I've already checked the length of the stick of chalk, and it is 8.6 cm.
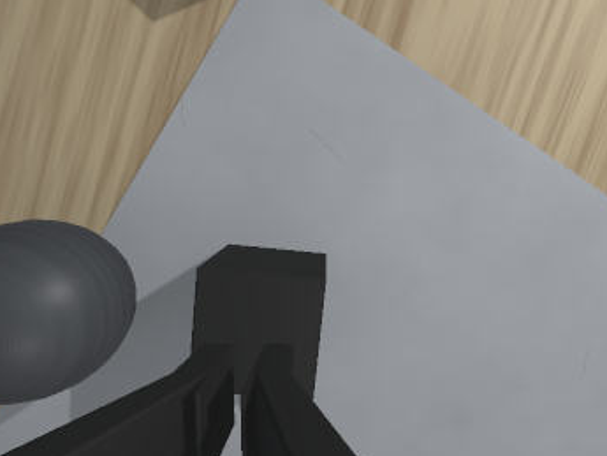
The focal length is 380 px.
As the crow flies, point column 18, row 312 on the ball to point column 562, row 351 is 22.9 cm.
